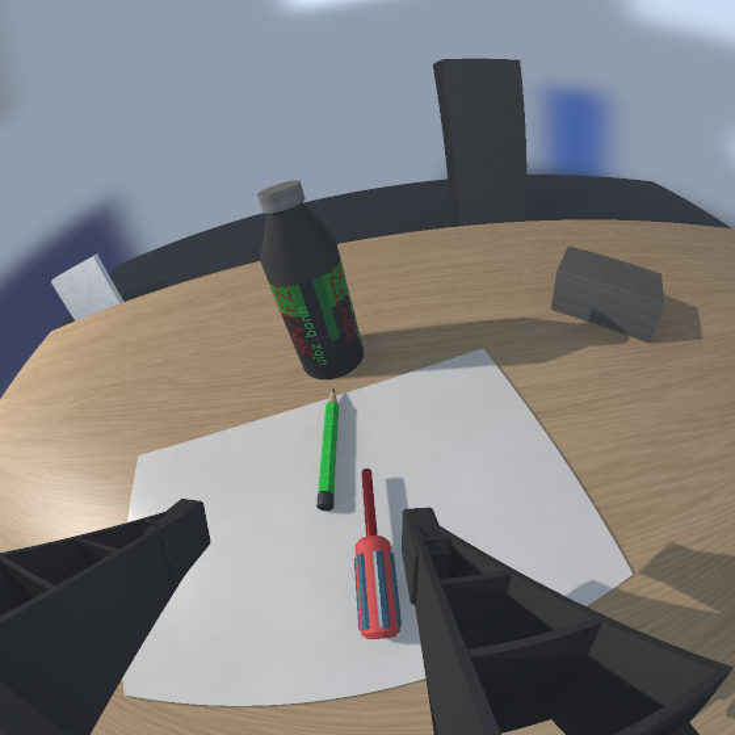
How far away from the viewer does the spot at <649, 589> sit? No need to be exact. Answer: 5 inches
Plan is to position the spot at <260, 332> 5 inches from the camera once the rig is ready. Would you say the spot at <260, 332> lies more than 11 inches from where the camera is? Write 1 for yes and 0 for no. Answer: 1
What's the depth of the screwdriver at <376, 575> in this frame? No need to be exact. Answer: 6 inches
